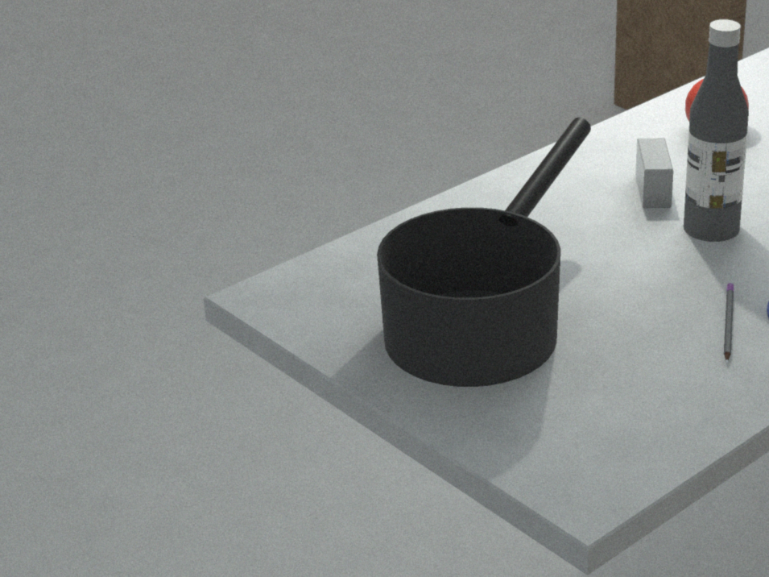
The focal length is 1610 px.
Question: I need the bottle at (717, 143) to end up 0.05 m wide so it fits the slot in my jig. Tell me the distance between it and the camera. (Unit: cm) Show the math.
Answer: Real span ≈ 5.8 cm
Edge pixels: (689, 128), (746, 132)
Span in pixels = √((746 - 689)² + (132 - 128)²) = 57 px
Distance from the camera = focal length · real span / span in pixels = 1610 · 5.8 / 57 = 163.8 cm
